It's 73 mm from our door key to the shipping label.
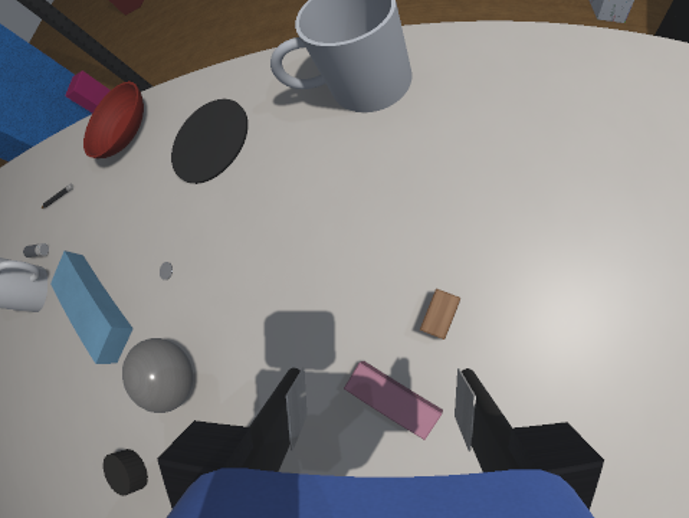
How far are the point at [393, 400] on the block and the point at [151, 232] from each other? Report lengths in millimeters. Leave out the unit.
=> 301
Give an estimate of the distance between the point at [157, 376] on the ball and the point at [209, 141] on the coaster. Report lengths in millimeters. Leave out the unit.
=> 235
